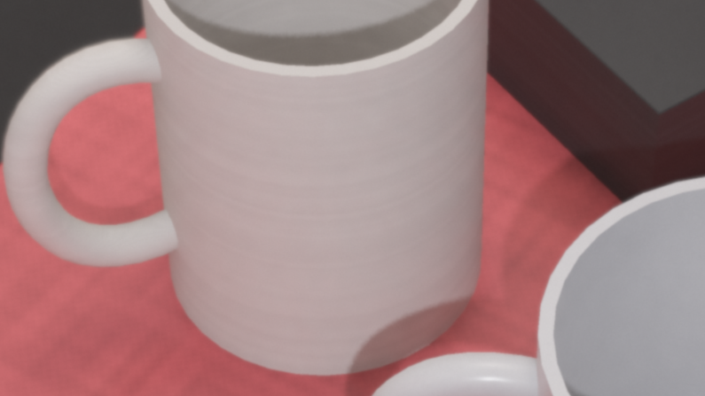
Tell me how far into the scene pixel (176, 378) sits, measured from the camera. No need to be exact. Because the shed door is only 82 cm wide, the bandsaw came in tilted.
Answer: 62 cm.
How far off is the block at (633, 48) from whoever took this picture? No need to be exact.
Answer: 63 cm.
